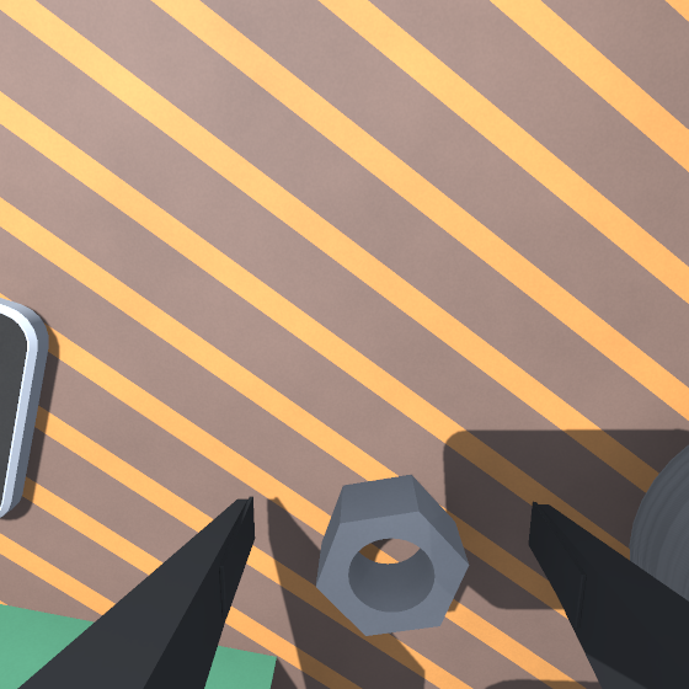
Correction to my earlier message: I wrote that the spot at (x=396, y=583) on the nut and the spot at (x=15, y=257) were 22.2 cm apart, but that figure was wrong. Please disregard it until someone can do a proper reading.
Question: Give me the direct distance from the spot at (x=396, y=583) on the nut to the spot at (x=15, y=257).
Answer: 15.2 cm

